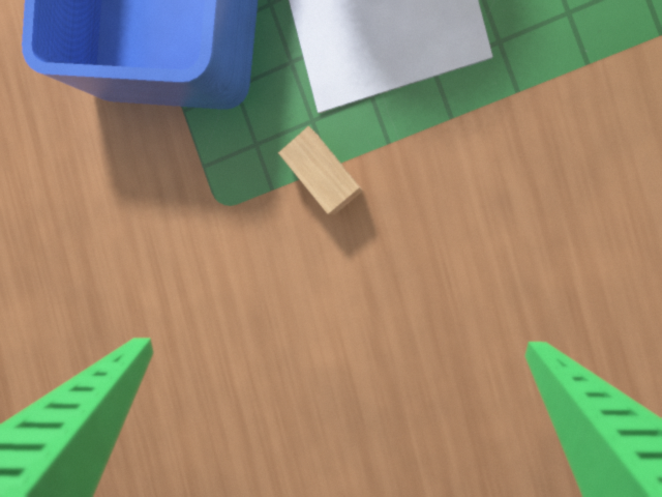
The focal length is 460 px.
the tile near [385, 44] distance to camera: 252 mm
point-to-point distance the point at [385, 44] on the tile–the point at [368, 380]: 189 mm
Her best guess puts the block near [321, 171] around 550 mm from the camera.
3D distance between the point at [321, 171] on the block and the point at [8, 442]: 190 mm
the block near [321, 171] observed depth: 244 mm
